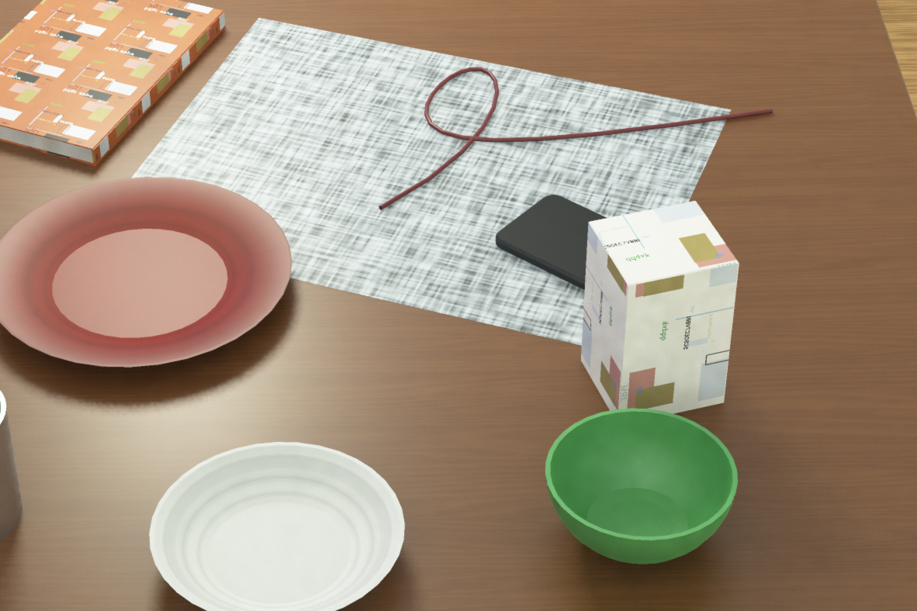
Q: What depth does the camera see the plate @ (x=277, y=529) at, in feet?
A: 4.7 feet.
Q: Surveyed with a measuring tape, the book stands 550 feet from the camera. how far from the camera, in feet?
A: Roughly 5.9 feet. The 550 feet figure must have the wrong number or unit.
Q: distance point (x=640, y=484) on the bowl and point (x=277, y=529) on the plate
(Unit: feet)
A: 0.8 feet.
